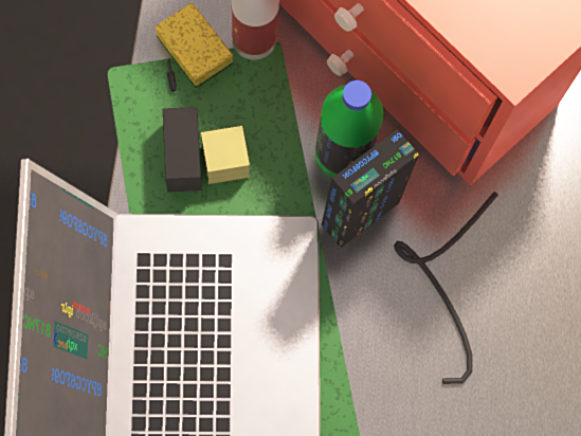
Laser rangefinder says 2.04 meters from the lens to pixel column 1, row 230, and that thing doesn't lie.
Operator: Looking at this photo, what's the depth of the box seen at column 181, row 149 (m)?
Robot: 1.31 meters
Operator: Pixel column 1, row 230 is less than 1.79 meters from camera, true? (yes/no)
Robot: no
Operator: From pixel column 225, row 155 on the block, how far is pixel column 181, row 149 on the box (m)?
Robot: 0.04 meters
